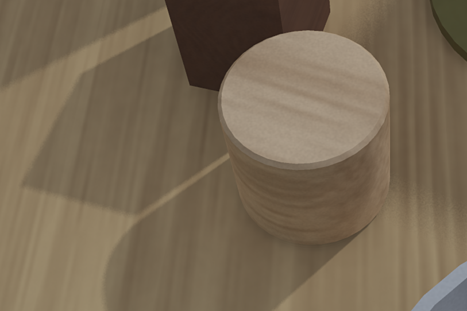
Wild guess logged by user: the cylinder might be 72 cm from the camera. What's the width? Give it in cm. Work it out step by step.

Depth ≈ 22.9 cm
Opposite edges: (224, 137), (389, 137)
Size in the image = 389 − 224 = 165 px
Focal length ≈ 930 px
Physical size = depth × size in the image / focal length = 22.9 × 165 / 930 = 4.1 cm
